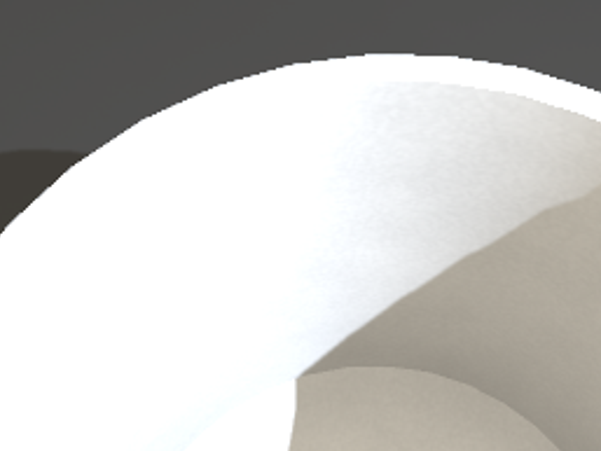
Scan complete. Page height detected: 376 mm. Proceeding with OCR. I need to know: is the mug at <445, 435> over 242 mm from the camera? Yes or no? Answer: no
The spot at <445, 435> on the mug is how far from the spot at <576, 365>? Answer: about 33 mm
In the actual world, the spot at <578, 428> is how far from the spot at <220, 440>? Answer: about 56 mm
